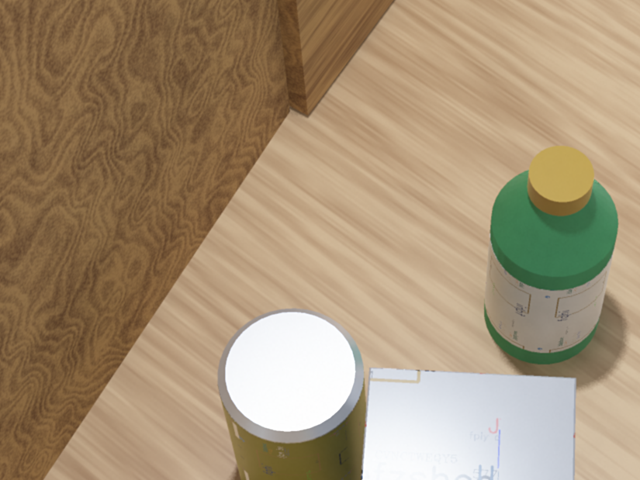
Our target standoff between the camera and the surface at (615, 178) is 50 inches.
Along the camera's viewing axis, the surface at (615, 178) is 38 inches out.
